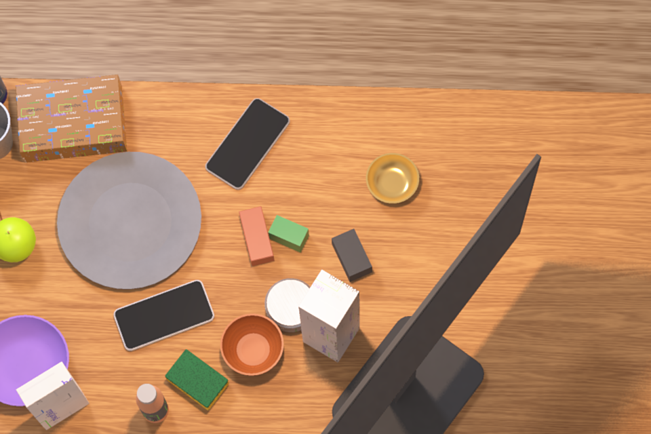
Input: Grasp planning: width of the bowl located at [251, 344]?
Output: 0.1 meters
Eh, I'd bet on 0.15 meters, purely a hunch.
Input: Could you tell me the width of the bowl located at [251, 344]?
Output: 0.1 meters
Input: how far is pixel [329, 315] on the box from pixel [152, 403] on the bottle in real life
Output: 0.32 meters
